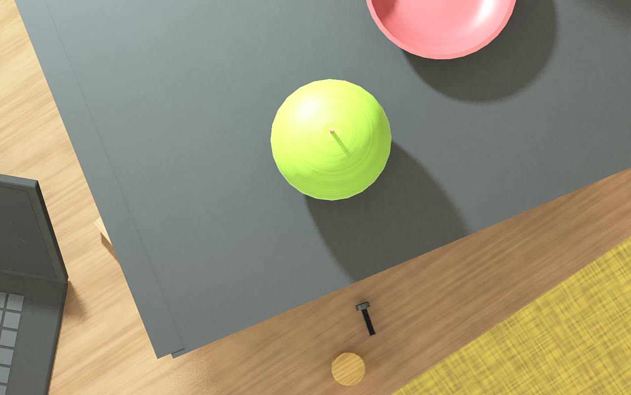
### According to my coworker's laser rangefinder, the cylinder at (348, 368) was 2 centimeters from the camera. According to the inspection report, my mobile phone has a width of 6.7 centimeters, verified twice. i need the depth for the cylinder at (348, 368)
About 113.8 centimeters, going by the photo. Is 2 centimeters a typo?

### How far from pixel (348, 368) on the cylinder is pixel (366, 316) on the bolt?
roughly 5.9 centimeters

